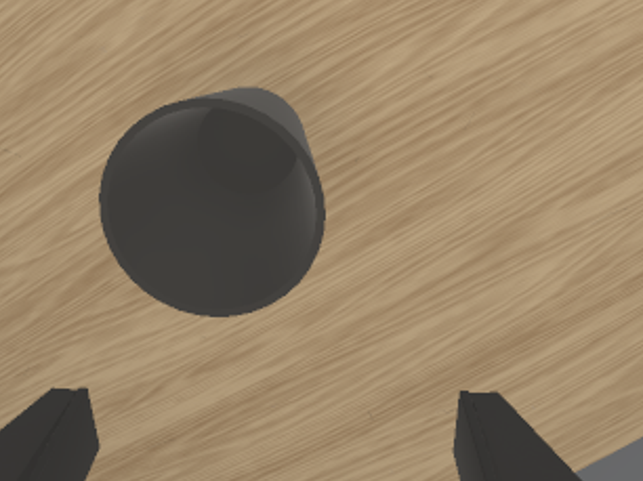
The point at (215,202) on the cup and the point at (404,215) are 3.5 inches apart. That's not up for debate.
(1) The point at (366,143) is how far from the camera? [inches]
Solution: 12.2 inches
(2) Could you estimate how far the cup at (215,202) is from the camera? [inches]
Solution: 11.8 inches
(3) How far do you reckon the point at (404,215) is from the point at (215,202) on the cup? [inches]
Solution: 3.5 inches
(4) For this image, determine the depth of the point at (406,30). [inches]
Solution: 11.5 inches
